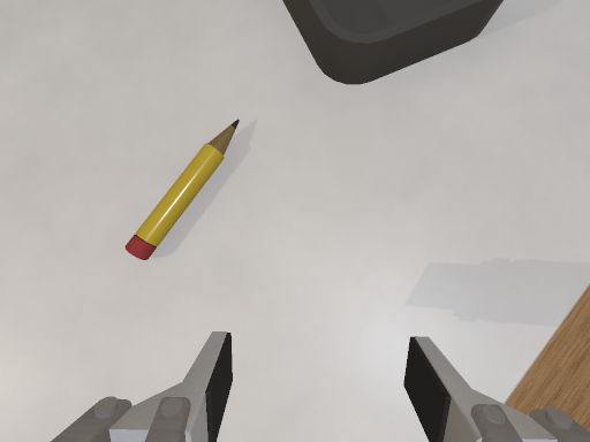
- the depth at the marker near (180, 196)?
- Estimated at 16.8 centimeters.
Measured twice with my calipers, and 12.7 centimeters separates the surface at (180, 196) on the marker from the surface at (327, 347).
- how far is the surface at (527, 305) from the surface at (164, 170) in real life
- Straight line: 24.4 centimeters.
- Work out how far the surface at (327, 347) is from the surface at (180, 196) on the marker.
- 12.7 centimeters
